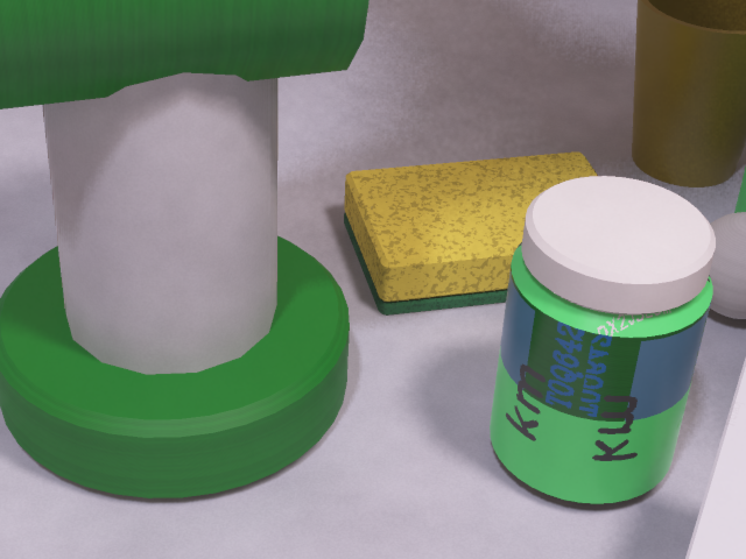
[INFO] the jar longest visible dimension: 10.8 cm
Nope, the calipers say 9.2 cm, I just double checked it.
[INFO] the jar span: 9.2 cm
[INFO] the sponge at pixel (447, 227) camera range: 45.8 cm
